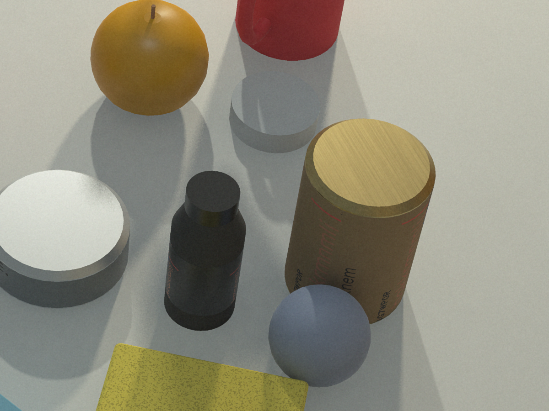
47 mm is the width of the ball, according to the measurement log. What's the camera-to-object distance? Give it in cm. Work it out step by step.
Actual span ≈ 4.7 cm (from the question)
Opposite edges: (272, 314), (366, 355)
Apparent span = √((366 − 272)² + (355 − 314)²) = 103 px
Focal length ≈ 1640 px
Distance from the camera = focal length × actual span / apparent span = 1640 × 4.7 / 103 = 74.8 cm
